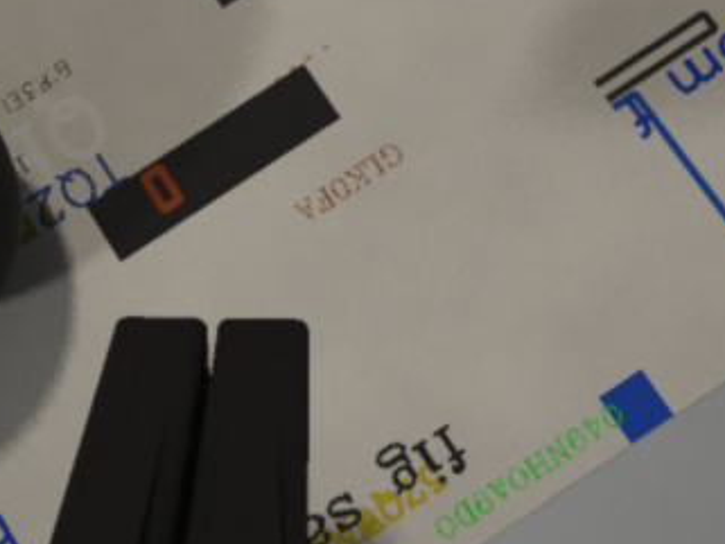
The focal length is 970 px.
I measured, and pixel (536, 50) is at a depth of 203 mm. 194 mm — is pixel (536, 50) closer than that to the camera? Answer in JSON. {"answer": false}
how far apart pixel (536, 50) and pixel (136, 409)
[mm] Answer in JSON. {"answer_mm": 130}
